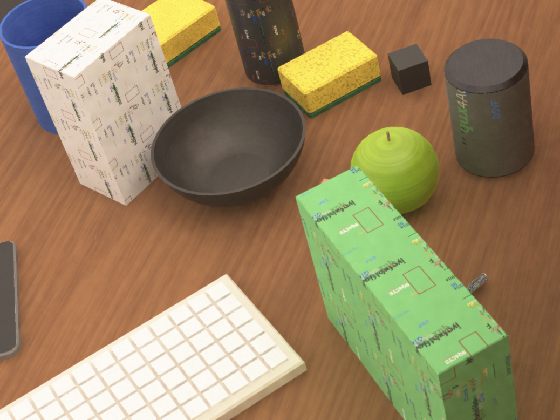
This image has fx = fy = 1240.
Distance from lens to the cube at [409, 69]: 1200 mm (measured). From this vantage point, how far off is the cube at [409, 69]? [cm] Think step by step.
Distance from the camera = 120.0 cm (given)
Answer: 120.0 cm
